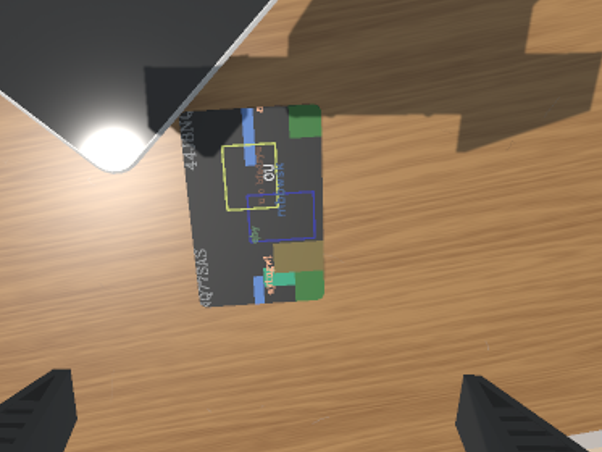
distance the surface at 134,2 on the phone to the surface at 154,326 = 13.5 centimetres
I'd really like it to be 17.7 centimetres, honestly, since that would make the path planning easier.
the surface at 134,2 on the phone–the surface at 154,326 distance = 13.5 centimetres
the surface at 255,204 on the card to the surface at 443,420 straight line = 14.7 centimetres
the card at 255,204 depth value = 22 centimetres
